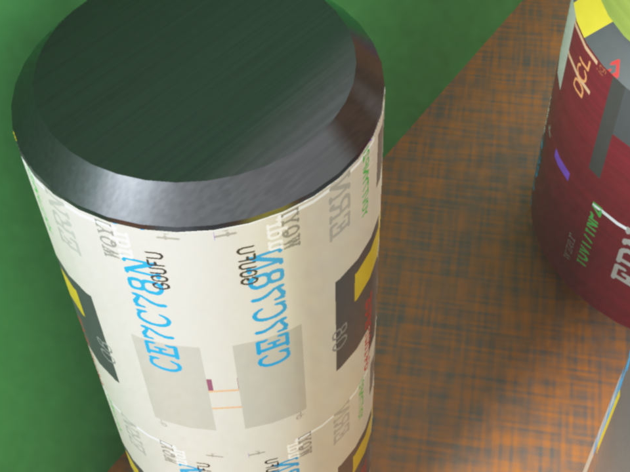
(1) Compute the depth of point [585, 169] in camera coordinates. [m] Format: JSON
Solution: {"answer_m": 0.246}
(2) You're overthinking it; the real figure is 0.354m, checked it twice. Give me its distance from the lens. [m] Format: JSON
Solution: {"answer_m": 0.354}
